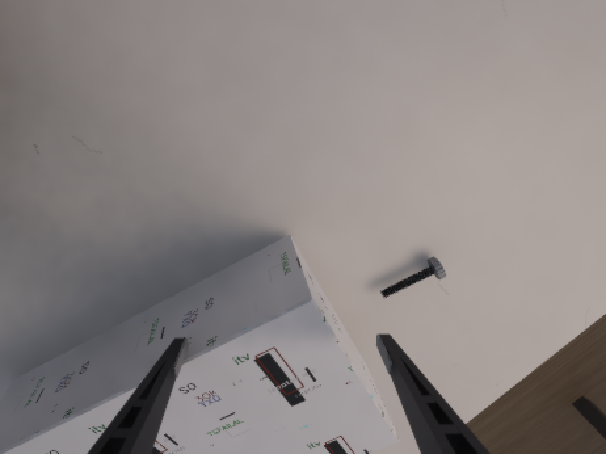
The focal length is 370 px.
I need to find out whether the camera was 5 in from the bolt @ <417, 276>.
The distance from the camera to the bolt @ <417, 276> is 6 in.
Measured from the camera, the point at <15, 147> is 4 in away.
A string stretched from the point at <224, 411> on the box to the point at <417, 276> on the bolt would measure 4 in.
